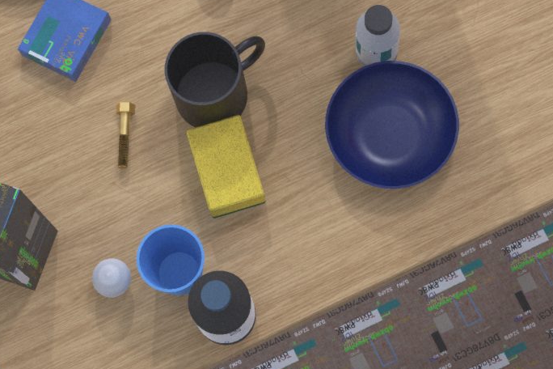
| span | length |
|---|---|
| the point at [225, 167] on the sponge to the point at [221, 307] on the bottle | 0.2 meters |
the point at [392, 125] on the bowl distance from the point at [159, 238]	0.3 meters
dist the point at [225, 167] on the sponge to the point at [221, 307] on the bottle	0.2 meters
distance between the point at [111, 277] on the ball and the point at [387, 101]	0.38 meters
